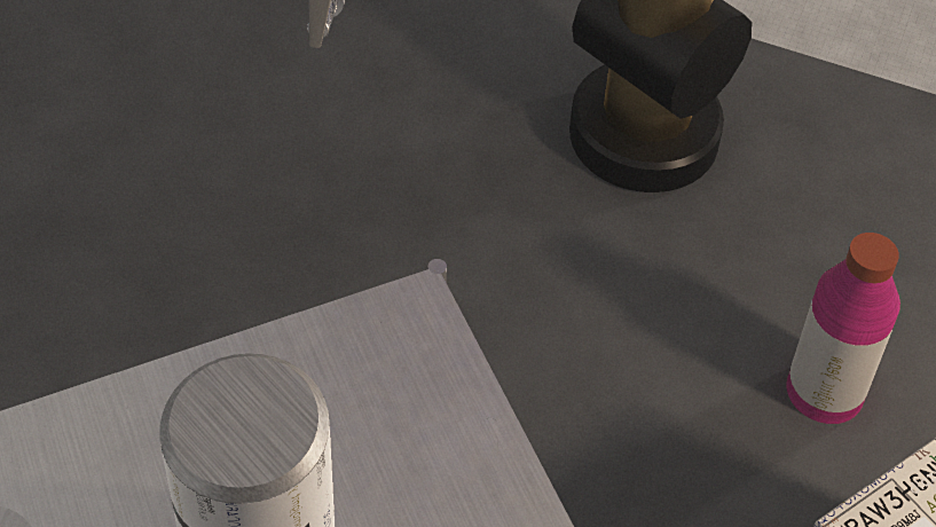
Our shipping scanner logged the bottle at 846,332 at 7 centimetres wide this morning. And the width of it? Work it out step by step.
True size ≈ 7.0 cm, as given
So the width is 7.0 cm.
